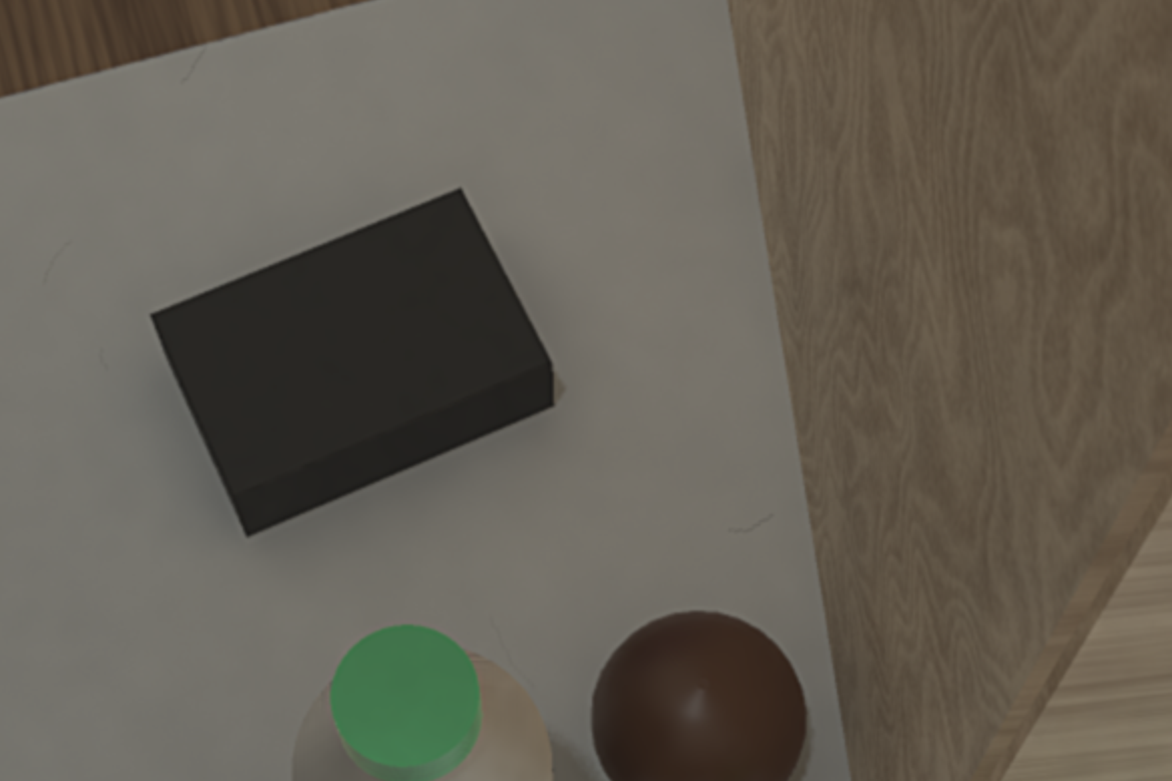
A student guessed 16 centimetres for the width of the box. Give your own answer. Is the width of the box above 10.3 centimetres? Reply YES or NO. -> NO
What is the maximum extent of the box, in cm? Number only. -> 9.7
